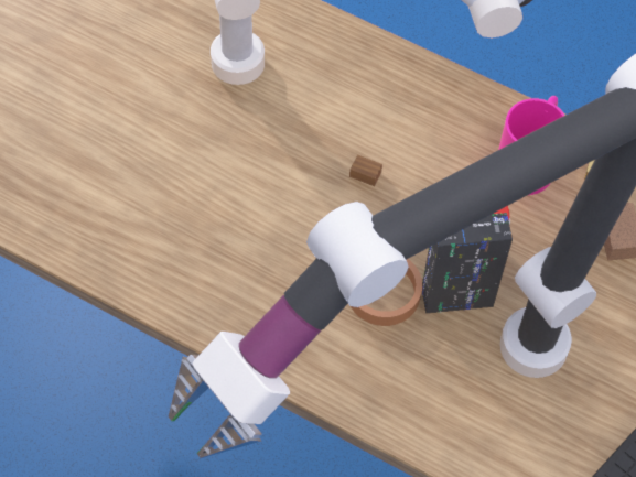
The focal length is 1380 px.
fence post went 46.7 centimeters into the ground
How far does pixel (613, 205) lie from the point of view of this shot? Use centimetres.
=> 135.6 centimeters
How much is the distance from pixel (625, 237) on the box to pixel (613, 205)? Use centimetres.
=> 36.7 centimeters
